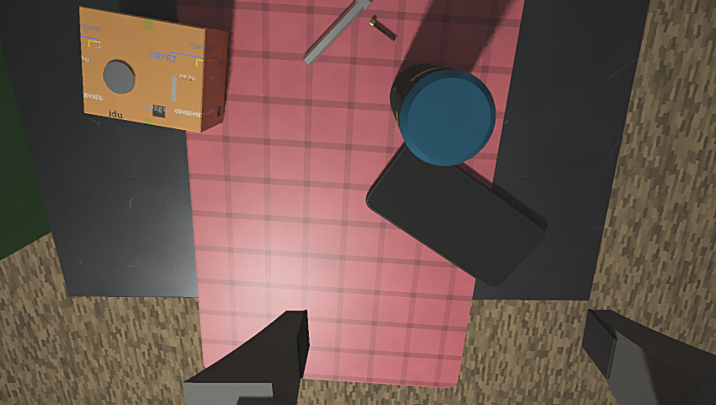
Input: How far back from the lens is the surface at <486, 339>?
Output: roughly 140.2 cm
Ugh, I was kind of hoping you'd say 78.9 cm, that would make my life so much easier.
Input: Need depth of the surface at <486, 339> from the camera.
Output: roughly 140.2 cm
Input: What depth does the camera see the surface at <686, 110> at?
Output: roughly 114.1 cm
